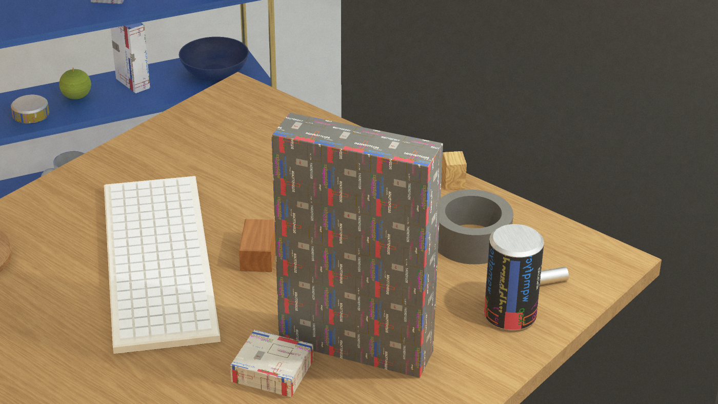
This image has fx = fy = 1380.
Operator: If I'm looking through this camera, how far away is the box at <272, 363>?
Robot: 1.63 meters.
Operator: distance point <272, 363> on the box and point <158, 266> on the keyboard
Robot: 0.26 meters.
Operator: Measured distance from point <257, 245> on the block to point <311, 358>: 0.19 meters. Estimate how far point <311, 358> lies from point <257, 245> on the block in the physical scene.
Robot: 0.19 meters.
